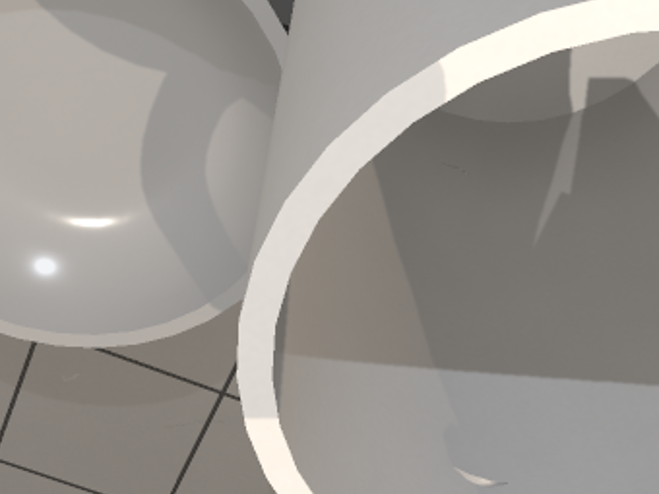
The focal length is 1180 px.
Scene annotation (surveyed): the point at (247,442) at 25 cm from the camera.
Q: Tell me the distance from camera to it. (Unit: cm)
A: 25
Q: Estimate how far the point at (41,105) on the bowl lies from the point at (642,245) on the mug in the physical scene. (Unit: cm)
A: 10
